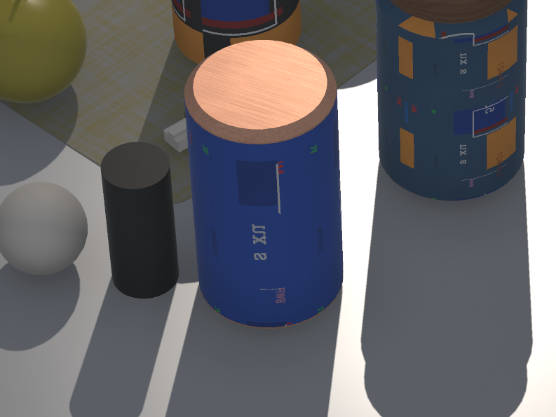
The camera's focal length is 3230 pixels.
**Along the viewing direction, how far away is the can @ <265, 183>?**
139 centimeters

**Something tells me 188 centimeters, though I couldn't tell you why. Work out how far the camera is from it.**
139 centimeters

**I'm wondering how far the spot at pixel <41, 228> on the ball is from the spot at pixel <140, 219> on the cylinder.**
5 centimeters

